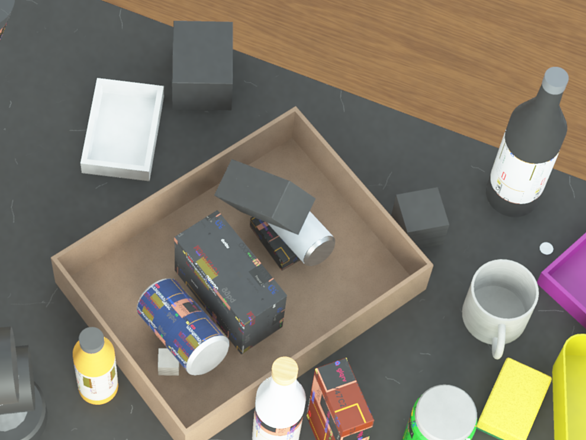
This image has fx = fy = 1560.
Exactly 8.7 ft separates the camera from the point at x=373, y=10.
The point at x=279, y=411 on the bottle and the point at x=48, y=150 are 1.4 ft apart.
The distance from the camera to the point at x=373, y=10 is 8.7 ft.
